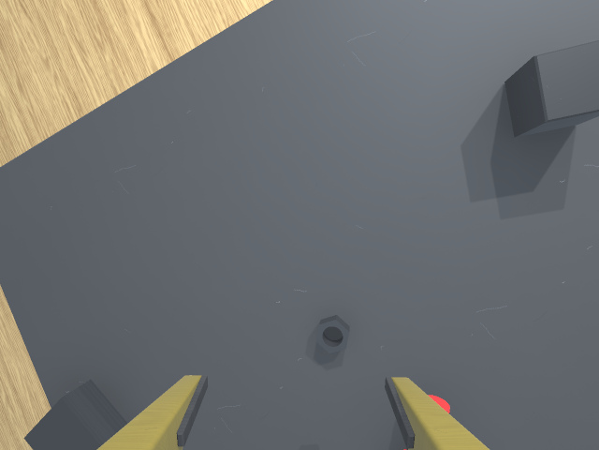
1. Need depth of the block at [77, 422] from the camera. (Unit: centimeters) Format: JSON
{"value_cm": 18.3}
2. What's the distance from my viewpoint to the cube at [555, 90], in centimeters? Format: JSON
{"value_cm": 12.9}
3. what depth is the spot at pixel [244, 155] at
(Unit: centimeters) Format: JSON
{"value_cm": 18.2}
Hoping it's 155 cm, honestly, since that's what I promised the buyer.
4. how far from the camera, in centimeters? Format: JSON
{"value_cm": 18.2}
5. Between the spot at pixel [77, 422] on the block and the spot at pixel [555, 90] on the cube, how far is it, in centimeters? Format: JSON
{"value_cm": 29}
